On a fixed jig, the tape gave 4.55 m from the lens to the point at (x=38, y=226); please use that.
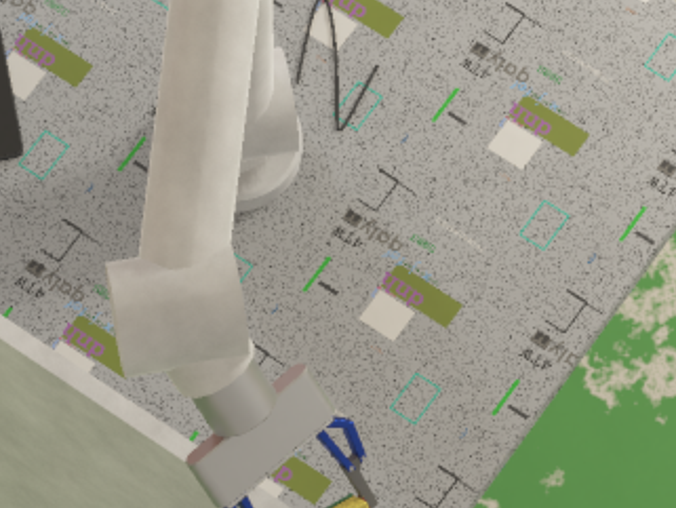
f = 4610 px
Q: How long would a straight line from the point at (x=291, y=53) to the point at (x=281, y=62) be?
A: Straight line: 0.17 m.
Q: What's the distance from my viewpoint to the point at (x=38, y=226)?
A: Depth: 4.55 m.
